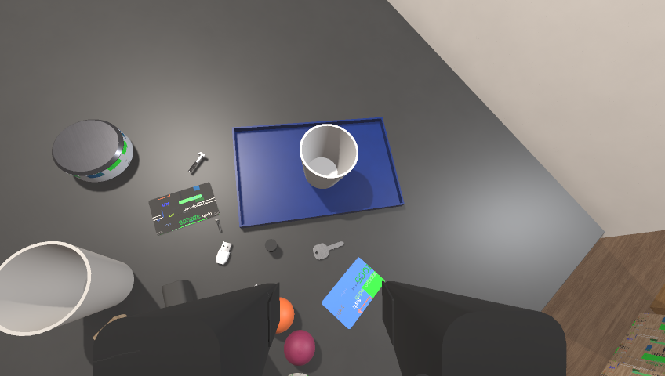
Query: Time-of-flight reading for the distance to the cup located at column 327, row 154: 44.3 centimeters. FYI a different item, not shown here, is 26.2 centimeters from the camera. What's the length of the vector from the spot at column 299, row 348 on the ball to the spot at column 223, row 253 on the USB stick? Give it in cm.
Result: I get 15.9 centimeters.
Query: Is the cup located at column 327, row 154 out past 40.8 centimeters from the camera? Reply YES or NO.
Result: YES.
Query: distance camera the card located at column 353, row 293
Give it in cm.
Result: It's 39.9 centimeters away.
